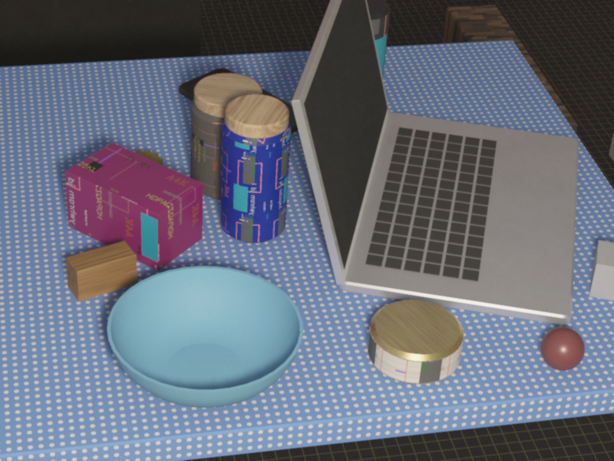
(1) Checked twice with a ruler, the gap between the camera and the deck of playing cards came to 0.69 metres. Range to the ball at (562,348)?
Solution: 1.23 metres
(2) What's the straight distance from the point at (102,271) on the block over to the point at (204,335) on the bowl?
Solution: 0.12 metres
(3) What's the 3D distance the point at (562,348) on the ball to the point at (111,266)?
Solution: 0.42 metres
